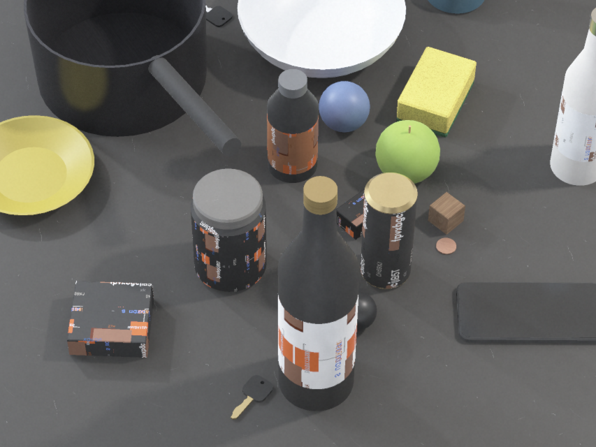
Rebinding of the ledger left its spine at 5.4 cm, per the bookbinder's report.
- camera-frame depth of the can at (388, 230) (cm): 183
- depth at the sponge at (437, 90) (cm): 203
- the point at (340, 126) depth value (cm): 201
